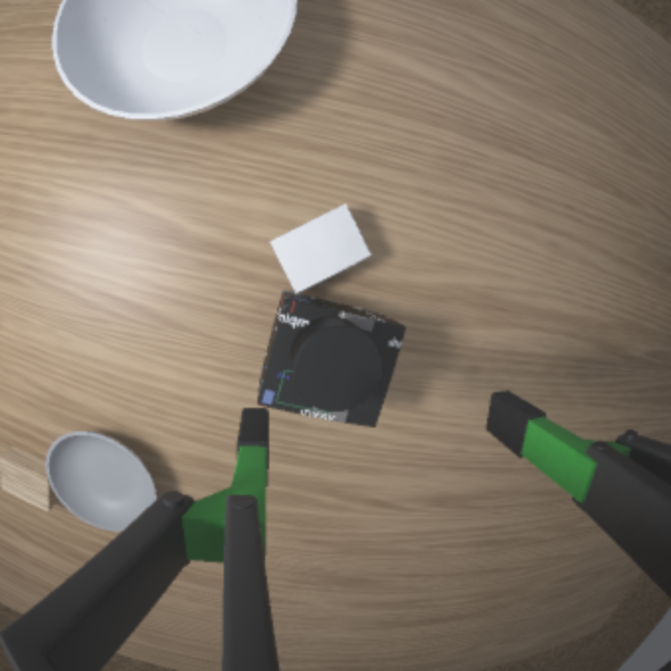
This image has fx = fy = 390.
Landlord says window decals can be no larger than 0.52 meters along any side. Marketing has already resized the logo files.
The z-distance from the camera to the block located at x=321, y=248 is 0.245 meters.
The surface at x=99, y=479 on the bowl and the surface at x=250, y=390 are 0.161 meters apart.
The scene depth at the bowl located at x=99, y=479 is 0.283 meters.
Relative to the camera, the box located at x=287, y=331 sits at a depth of 0.223 meters.
